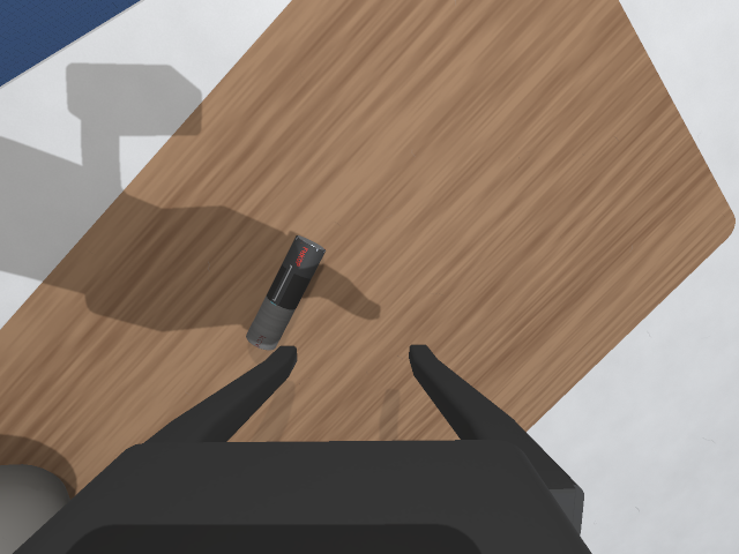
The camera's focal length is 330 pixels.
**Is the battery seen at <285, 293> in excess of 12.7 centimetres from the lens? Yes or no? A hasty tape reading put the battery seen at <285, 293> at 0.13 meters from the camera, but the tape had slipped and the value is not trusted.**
Yes.

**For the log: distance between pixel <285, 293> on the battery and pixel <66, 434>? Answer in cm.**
Approximately 15.8 centimetres.

